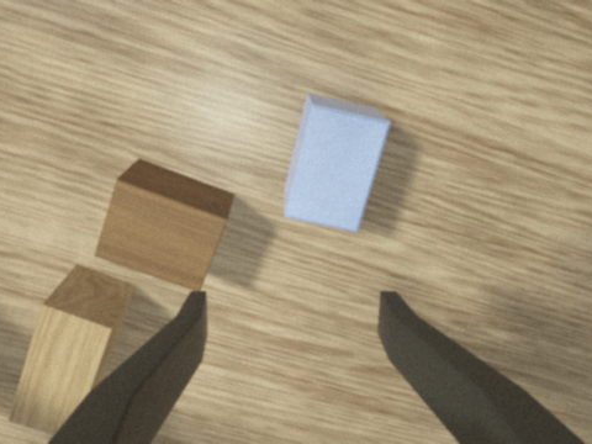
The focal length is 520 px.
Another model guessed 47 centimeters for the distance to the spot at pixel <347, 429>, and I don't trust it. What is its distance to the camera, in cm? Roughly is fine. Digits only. 37
